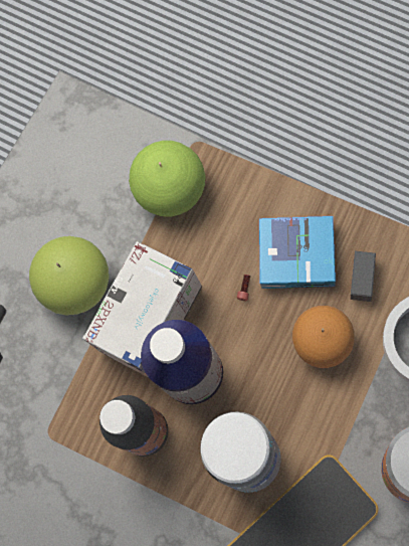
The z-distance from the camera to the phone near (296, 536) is 40.8 in.
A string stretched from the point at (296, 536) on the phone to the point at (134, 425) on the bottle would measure 8.3 in.
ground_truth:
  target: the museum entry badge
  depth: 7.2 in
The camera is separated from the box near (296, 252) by 42.8 in.
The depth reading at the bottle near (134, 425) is 38 in.
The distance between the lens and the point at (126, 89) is 84.5 in.
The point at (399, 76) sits 81.7 in from the camera.
